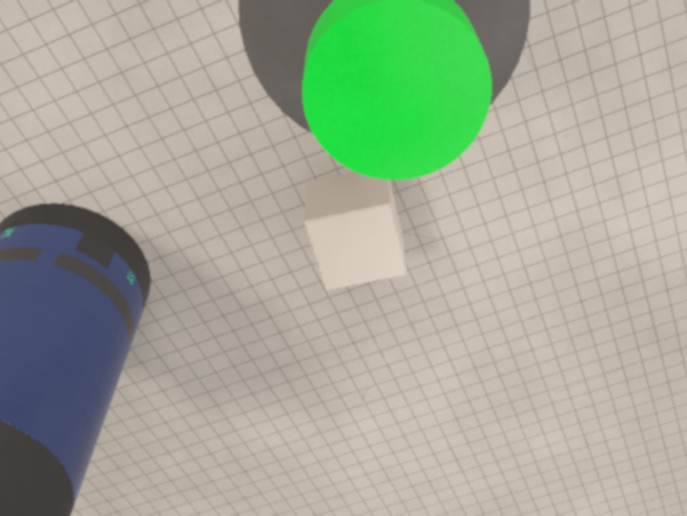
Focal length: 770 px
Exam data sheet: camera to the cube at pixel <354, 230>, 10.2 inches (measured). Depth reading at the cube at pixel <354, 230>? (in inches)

That's 10.2 inches.

